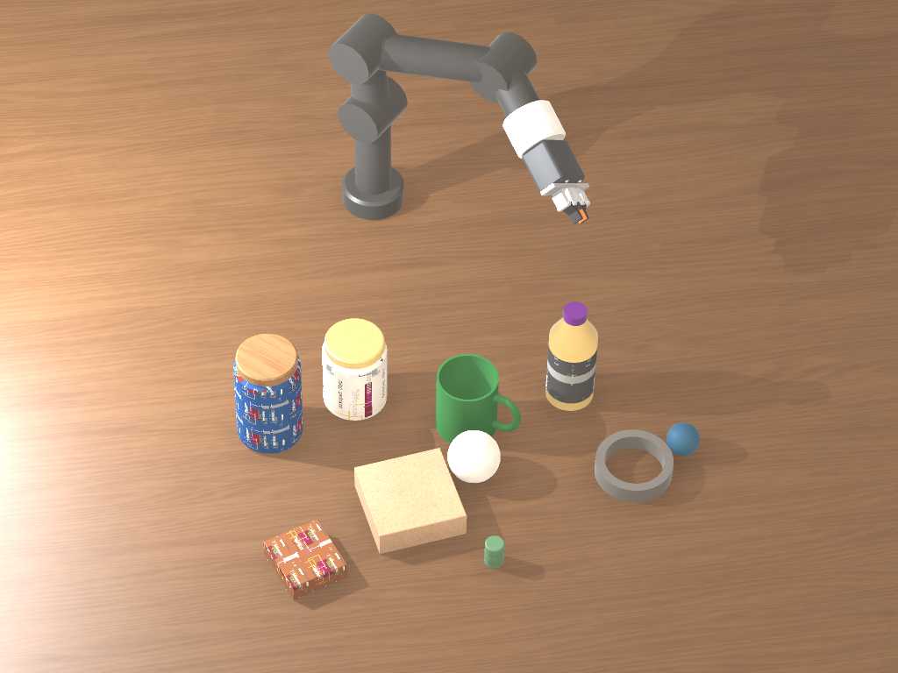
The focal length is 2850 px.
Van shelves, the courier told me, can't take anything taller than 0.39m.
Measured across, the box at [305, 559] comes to 0.08m.
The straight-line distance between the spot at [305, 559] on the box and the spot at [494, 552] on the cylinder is 0.23m.
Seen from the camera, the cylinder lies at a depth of 3.49m.
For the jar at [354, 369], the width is 0.08m.
